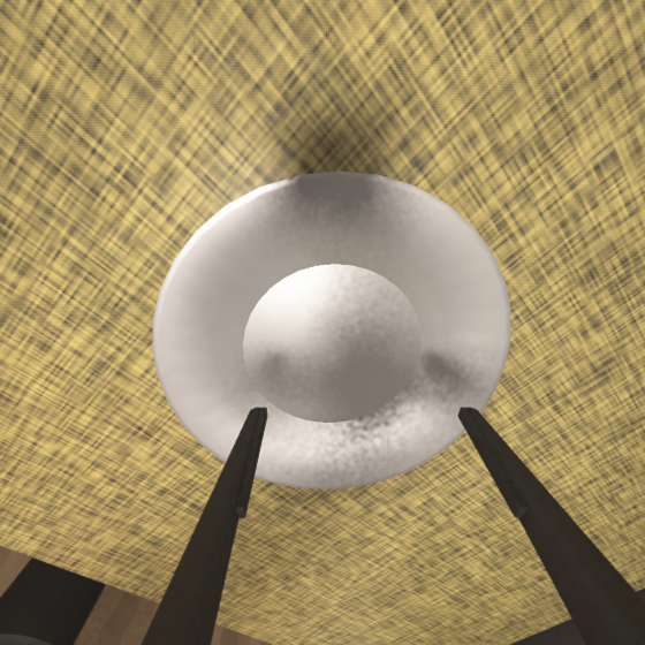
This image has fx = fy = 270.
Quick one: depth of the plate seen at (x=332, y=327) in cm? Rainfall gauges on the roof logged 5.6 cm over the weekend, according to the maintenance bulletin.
15.8 centimeters.
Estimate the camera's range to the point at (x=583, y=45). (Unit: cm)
11.6 centimeters.
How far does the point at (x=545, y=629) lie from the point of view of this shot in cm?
34.1 centimeters.
